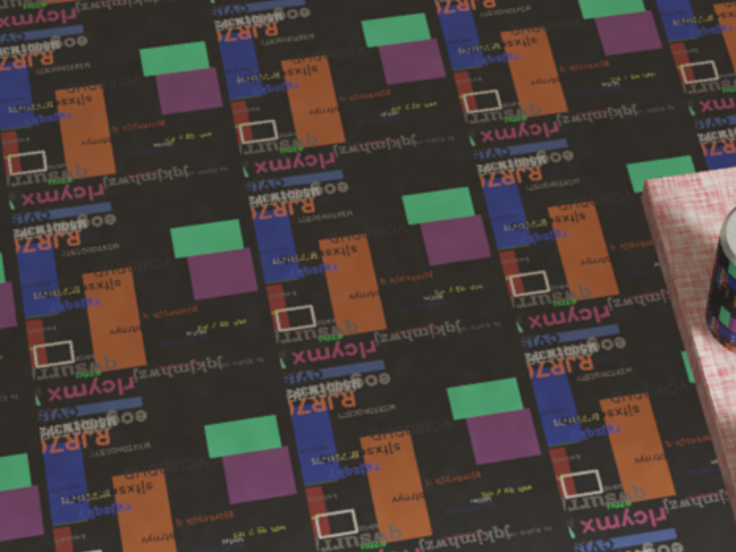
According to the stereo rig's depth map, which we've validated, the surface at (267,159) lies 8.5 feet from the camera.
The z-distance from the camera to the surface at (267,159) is 8.5 feet.
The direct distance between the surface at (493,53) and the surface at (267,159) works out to 0.9 feet.
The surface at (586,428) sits 7.9 feet from the camera.
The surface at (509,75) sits 8.7 feet from the camera.
